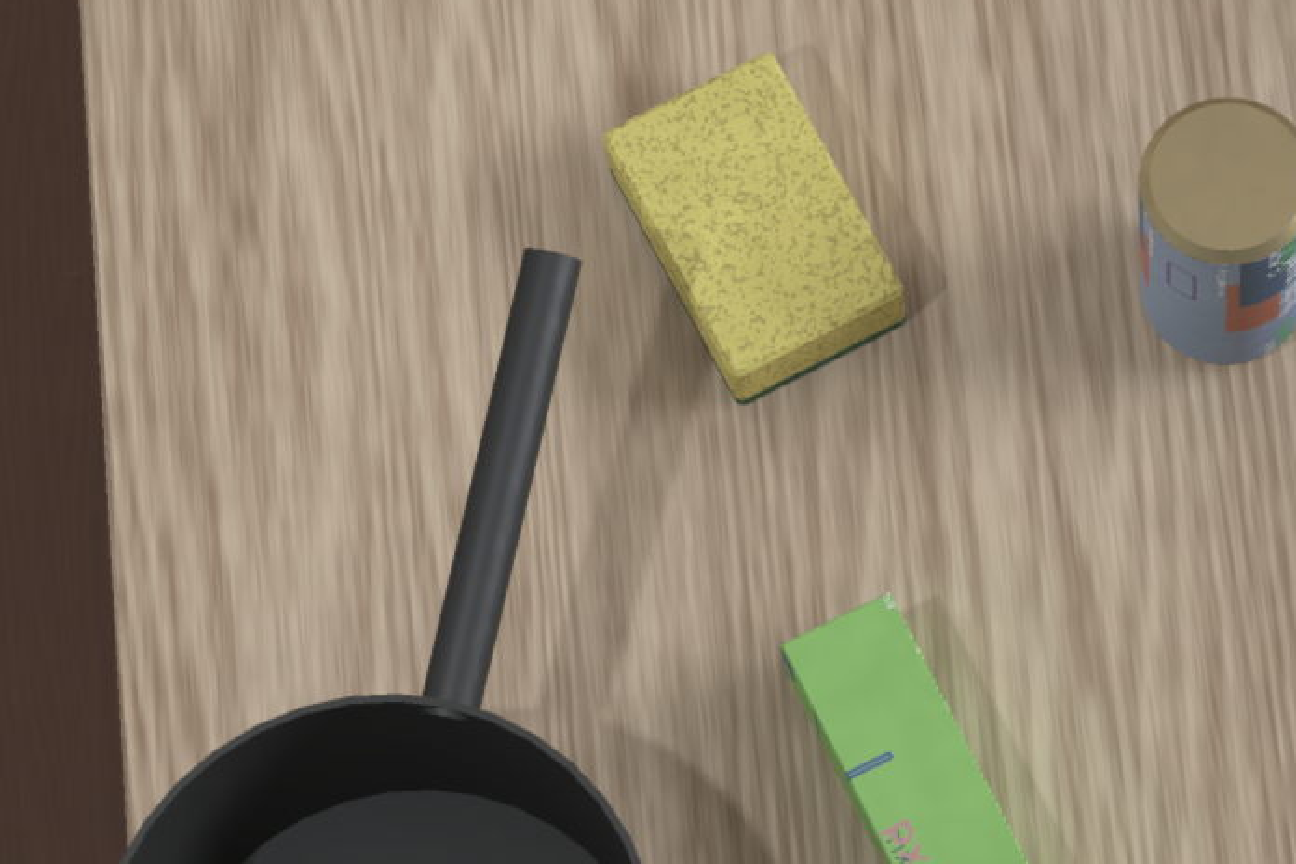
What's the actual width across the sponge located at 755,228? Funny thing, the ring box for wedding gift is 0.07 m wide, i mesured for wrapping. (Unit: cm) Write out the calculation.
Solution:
Depth ≈ 229.8 cm
Opposite edges: (667, 275), (842, 180)
Apparent span = √((842 - 667)² + (275 - 180)²) = 199 px
Focal length ≈ 6010 px
Actual span = depth × apparent span / focal length = 229.8 × 199 / 6010 = 7.6 cm
